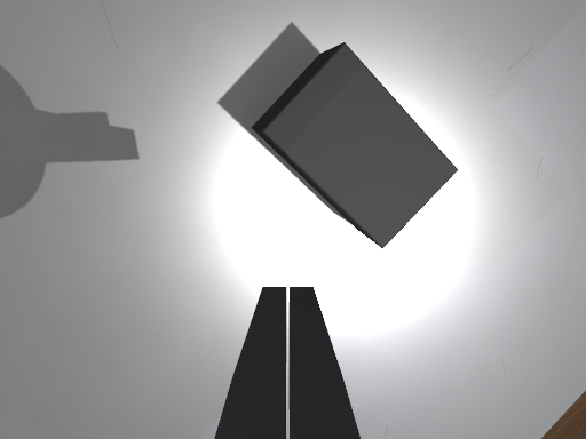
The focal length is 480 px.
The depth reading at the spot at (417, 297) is 33cm.
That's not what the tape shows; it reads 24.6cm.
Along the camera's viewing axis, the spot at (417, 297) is 24.6cm out.
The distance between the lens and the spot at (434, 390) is 26.1cm.
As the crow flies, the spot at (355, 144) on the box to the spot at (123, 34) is 10.5cm.
